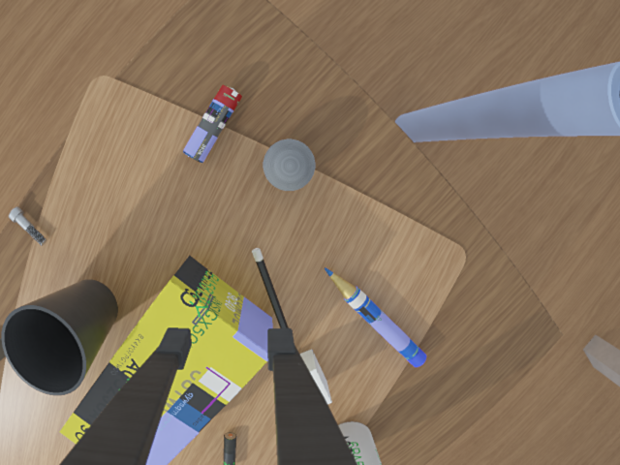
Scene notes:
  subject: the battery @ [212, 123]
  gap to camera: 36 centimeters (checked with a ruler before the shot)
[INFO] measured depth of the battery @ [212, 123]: 36 centimeters
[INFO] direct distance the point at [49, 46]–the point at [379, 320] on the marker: 140.8 centimeters
